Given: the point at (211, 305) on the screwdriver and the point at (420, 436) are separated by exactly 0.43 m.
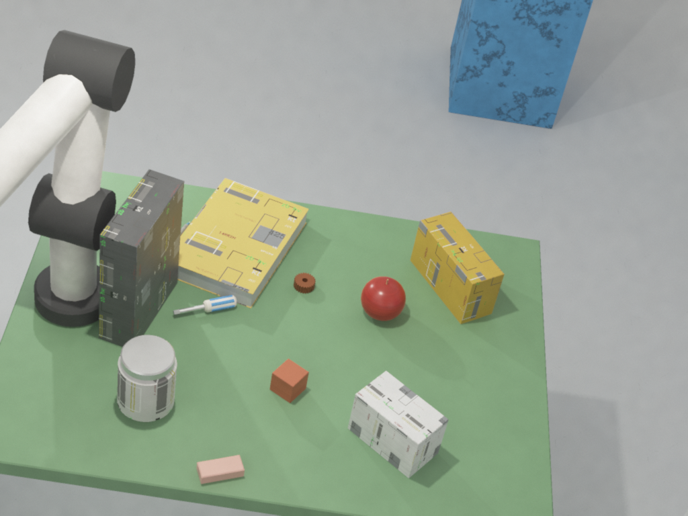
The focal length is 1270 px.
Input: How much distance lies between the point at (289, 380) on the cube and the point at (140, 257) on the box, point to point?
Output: Straight line: 0.29 m.
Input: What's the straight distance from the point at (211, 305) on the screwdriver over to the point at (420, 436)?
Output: It's 0.43 m, as stated.
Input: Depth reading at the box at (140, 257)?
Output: Depth: 1.85 m.
